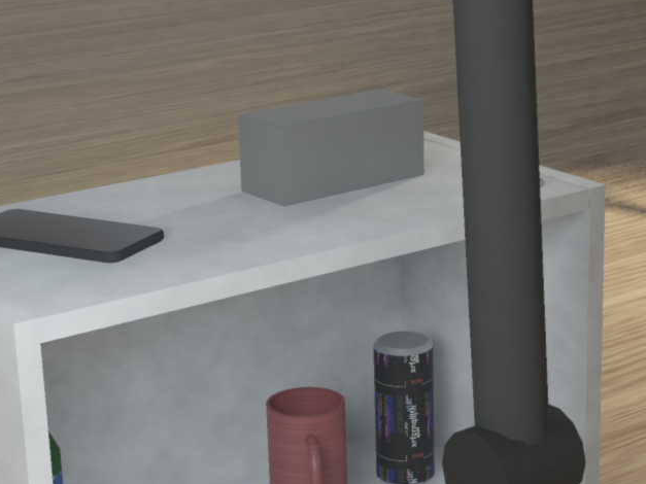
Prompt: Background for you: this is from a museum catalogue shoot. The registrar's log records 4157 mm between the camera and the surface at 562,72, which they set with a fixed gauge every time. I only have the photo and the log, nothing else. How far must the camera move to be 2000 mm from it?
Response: 2157 mm

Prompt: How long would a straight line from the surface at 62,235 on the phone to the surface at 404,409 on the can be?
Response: 481 mm

